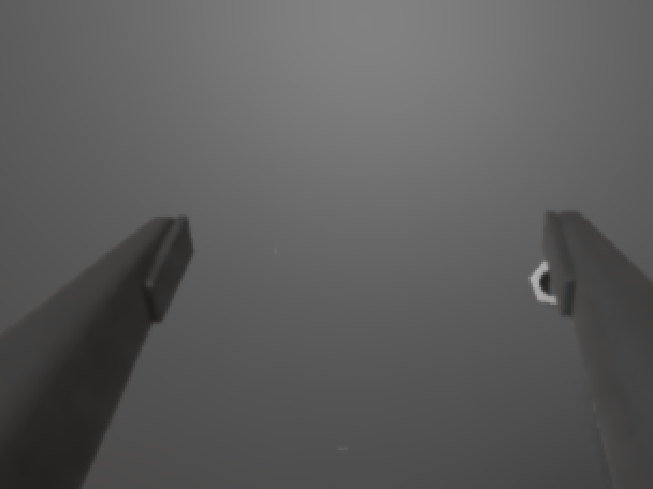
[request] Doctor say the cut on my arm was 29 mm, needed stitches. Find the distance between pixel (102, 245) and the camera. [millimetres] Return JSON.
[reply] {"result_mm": 378}
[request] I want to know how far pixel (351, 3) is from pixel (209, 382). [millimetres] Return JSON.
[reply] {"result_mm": 190}
